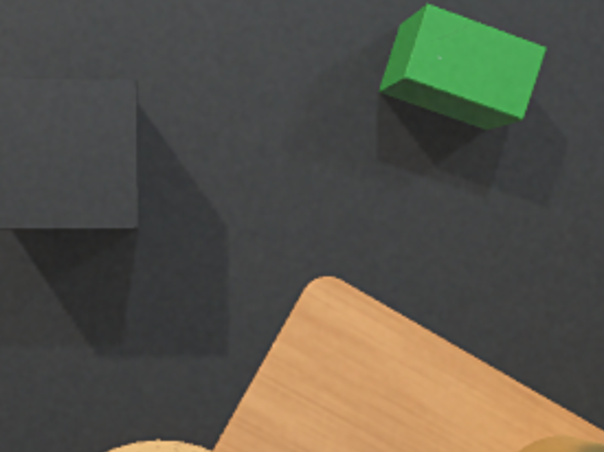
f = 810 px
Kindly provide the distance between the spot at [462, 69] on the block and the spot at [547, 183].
6.9cm.

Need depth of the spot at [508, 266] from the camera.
33.3cm.

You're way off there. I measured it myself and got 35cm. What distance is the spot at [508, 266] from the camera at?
35cm.

